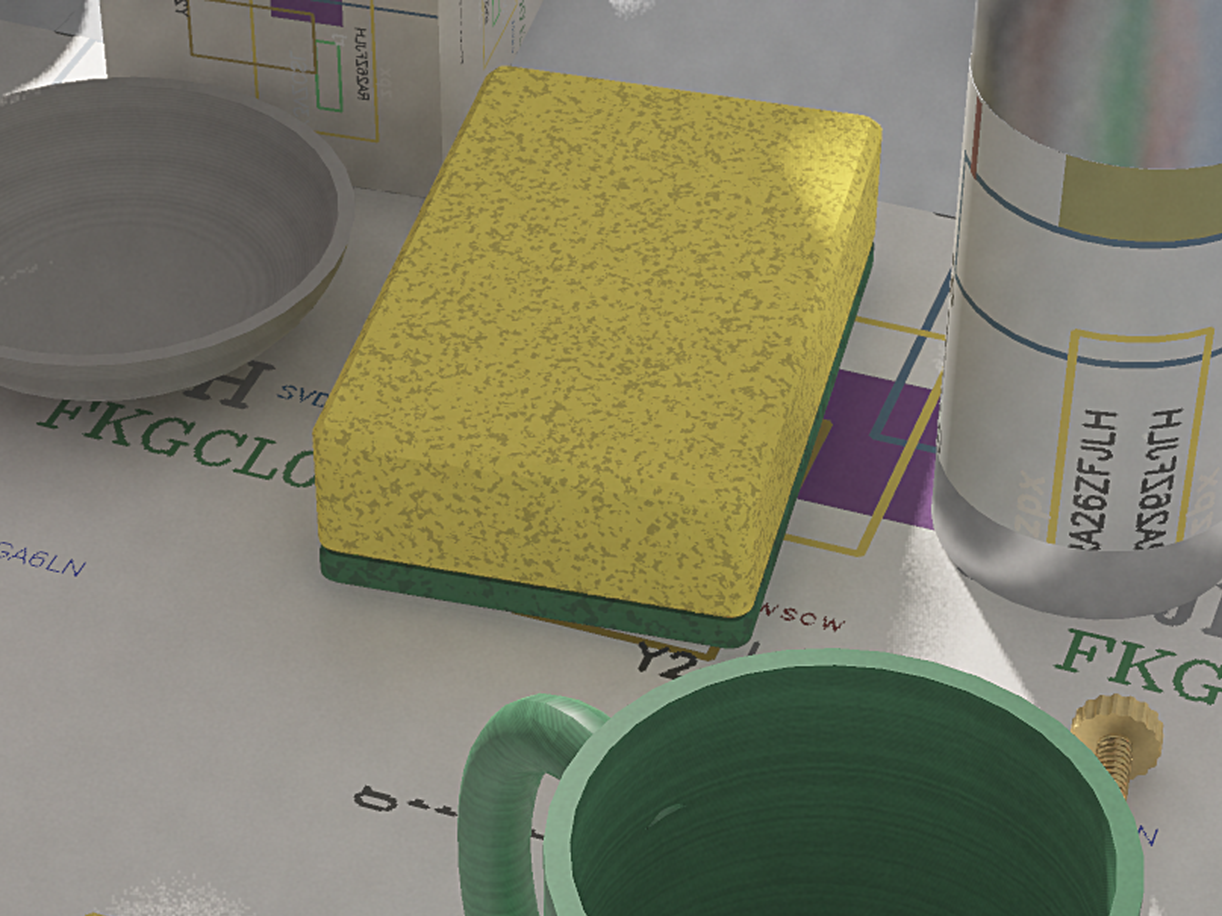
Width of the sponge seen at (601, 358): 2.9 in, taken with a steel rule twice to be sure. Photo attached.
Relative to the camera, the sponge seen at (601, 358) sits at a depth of 21.5 in.
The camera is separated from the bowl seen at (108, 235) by 24.2 in.
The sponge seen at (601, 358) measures 2.9 in across.
